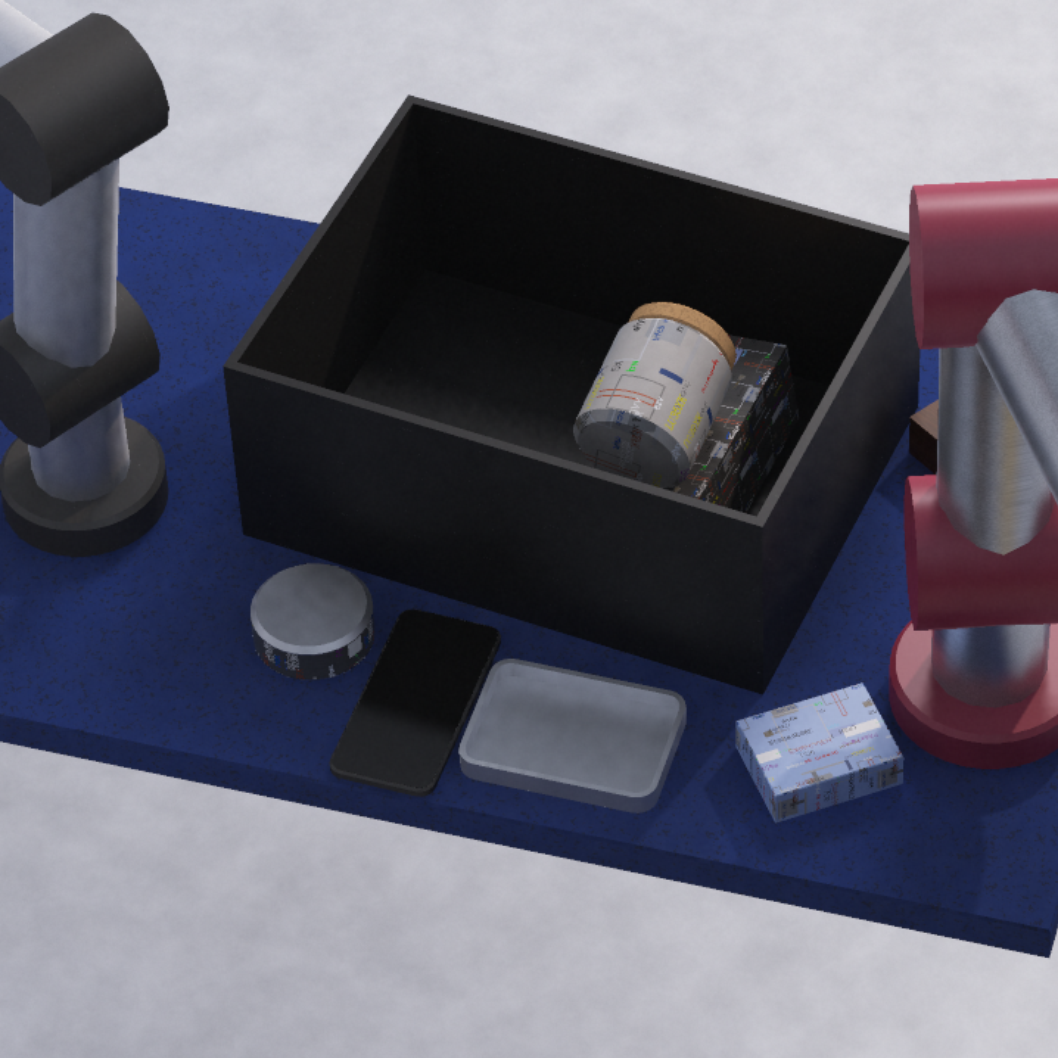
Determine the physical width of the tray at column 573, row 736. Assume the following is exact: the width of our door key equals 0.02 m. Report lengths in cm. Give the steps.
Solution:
Distance: about 322.9 cm
Edges: (473, 714), (673, 756)
Size in the image = sqrt((673 - 473)^2 + (756 - 714)^2) = 204 px
Focal length: about 4740 px
Physical size = distance * size in the image / focal length = 322.9 * 204 / 4740 = 13.9 cm
